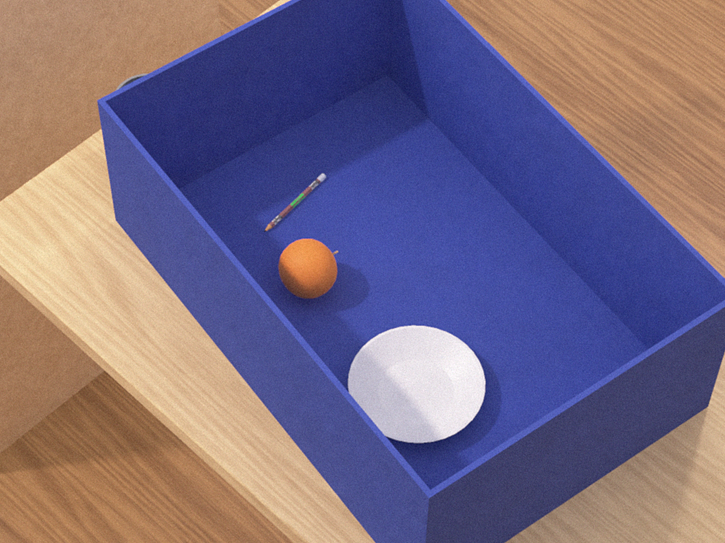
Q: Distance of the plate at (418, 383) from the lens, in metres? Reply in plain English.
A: It's 2.17 meters away.
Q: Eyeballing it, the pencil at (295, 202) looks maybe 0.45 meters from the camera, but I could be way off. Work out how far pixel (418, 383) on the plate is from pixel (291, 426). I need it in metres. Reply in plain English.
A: Approximately 0.16 meters.
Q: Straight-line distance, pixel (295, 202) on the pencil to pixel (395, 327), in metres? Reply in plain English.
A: Roughly 0.21 meters in a straight line.
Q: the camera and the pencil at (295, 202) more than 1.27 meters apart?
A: yes
